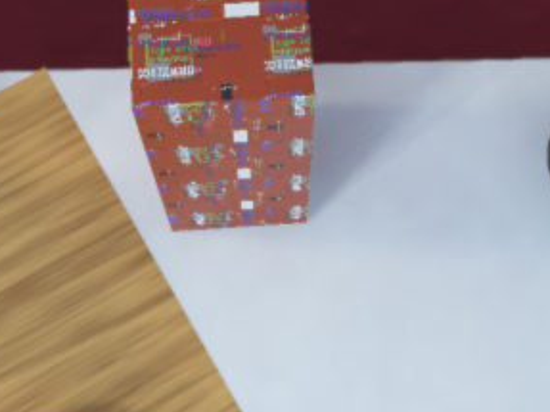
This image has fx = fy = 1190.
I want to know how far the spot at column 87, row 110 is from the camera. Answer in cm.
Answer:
69.1
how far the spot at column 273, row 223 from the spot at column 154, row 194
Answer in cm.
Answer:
7
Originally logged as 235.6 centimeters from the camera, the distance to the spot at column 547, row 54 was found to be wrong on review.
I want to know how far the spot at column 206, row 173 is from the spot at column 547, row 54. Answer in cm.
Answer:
82
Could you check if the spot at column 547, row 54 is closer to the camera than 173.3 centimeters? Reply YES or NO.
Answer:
YES
